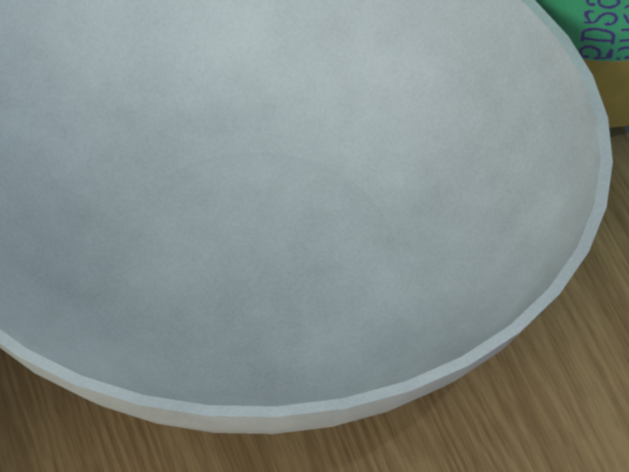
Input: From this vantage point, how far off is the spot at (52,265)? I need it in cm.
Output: 57.9 cm
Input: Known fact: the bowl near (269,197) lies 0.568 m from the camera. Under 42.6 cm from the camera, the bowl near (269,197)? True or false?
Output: False
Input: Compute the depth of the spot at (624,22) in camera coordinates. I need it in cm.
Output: 55.6 cm
